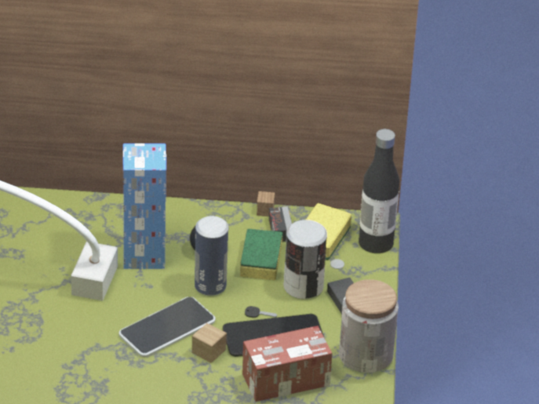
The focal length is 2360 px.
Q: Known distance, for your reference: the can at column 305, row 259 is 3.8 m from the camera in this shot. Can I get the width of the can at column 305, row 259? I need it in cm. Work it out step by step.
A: Distance from the camera: about 380.0 cm, as given
Endpoints: (285, 258), (325, 260)
Size in pixels = sqrt((325 - 285)^2 + (260 - 258)^2) = 40 px
True size = distance from the camera * size in pixels / focal length = 380.0 * 40 / 2360 = 6.4 cm
